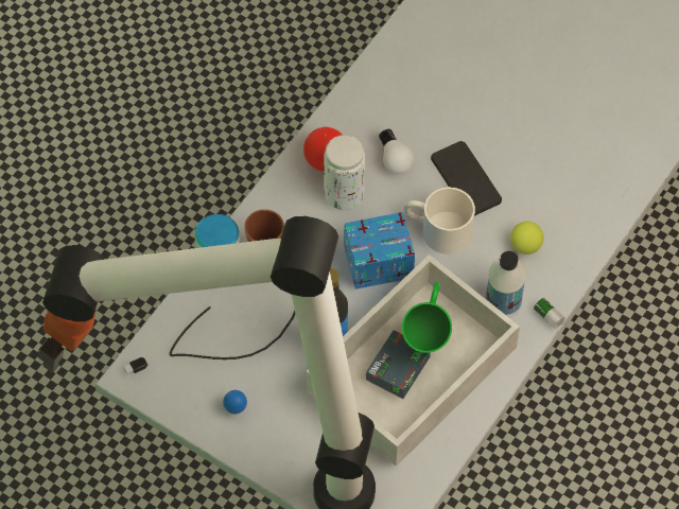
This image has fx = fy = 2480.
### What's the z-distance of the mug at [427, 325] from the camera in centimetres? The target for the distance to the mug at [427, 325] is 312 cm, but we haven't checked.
411

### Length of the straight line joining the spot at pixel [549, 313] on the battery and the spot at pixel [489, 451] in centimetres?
90

